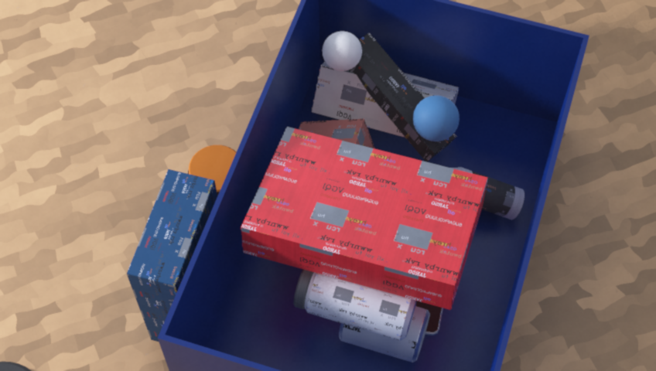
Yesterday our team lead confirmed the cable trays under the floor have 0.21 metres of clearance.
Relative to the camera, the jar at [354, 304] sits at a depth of 1.49 metres.
